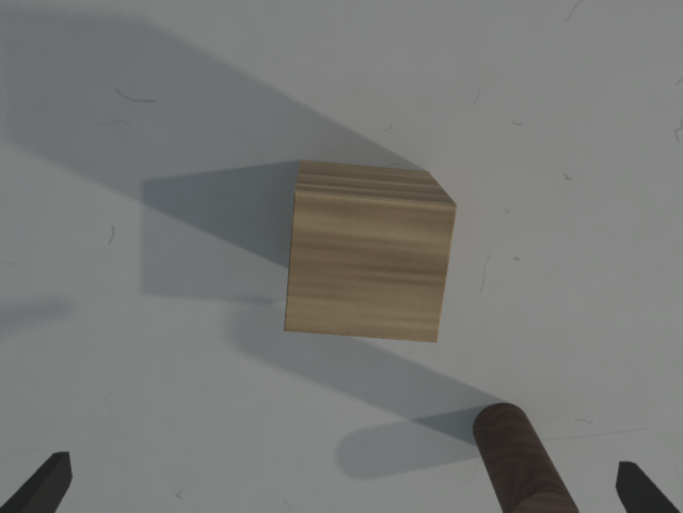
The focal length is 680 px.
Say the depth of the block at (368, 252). Estimated at 21.3 centimetres.
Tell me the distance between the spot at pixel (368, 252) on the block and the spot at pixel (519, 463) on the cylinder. Around 10.8 centimetres, point to point.
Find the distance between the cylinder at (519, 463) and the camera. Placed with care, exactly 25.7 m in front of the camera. I think there's been a mix-up: it looks like 25.7 centimetres, not 25.7 m.
